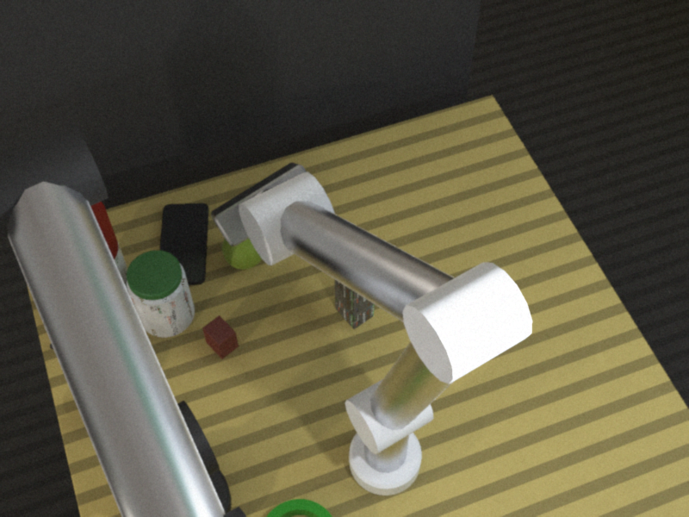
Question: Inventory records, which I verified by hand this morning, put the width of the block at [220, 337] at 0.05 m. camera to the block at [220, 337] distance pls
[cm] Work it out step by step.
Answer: Real size = 5.0 cm (from the question)
Edge pixels: (208, 324), (233, 350)
Size in pixels = sqrt((233 - 208)^2 + (350 - 324)^2) = 36 px
Focal length ≈ 950 px
Distance = focal length * real size / size in pixels = 950 * 5.0 / 36 = 131.9 cm
